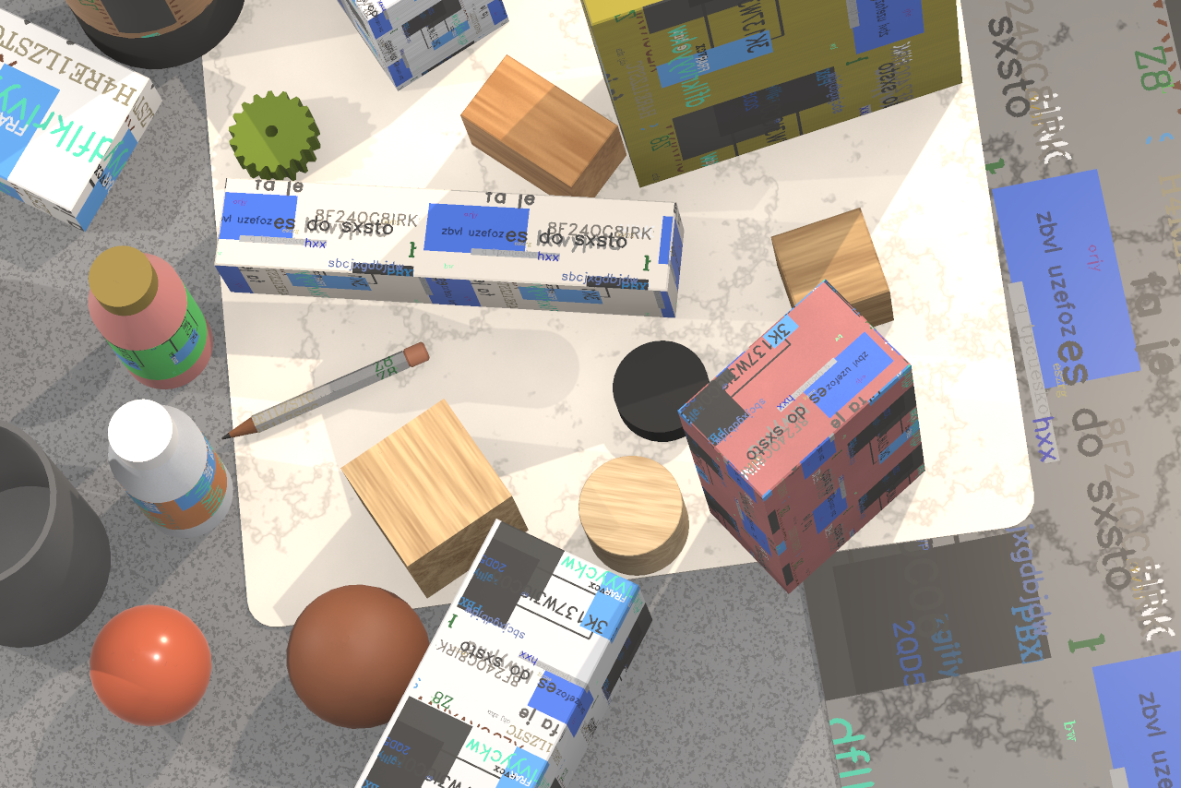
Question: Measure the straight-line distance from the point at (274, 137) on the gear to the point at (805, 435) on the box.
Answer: 0.37 meters.

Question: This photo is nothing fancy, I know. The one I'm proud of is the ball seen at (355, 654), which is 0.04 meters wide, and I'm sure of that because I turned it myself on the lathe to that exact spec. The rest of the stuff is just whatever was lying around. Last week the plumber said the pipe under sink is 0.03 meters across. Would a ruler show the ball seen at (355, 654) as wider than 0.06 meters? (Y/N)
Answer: N.

